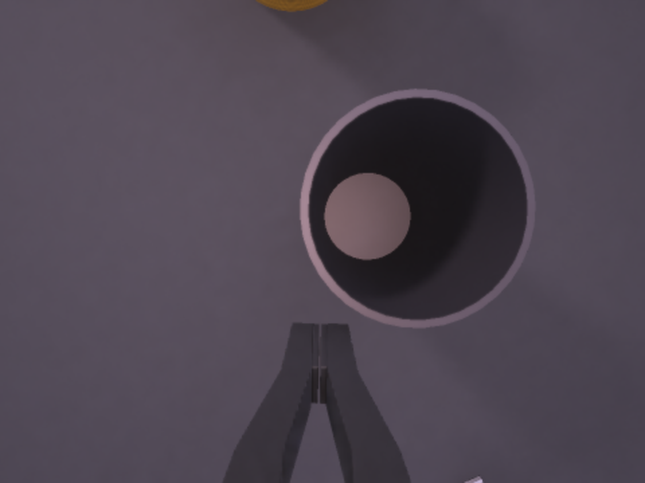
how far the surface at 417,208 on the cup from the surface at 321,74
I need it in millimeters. Approx. 105 mm.
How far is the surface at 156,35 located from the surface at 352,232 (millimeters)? Approx. 174 mm.
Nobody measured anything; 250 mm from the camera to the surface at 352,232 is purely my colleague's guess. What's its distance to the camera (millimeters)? Approx. 257 mm.
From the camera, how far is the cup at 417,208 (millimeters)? Approx. 247 mm.
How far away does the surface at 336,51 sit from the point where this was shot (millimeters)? Approx. 256 mm.
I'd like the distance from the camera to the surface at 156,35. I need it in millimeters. Approx. 249 mm.
